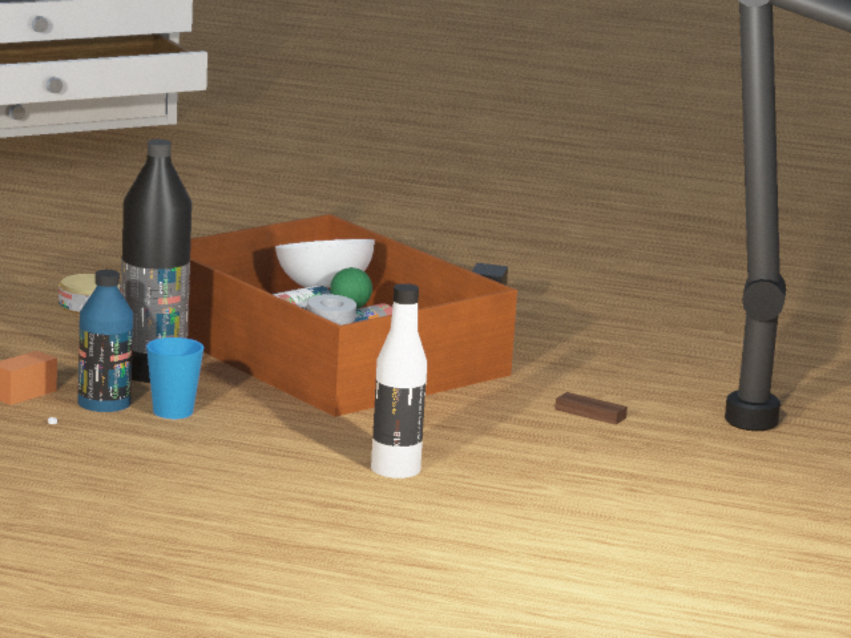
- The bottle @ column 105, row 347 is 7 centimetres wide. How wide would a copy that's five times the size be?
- 35 centimetres
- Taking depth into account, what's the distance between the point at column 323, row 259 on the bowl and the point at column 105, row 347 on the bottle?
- ~43 centimetres
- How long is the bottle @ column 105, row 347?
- ~19 centimetres
